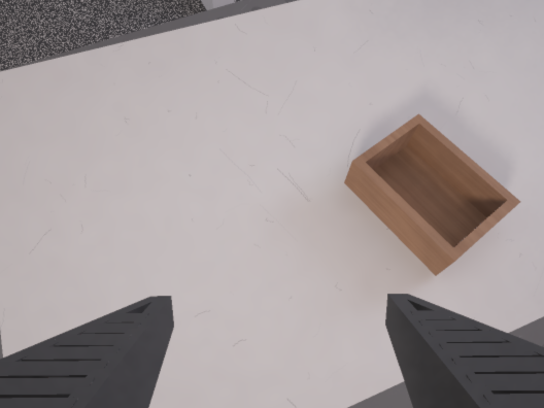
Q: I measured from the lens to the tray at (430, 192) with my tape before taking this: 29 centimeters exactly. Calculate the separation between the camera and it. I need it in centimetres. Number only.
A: 29
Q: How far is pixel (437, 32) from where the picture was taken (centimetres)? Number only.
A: 36.9
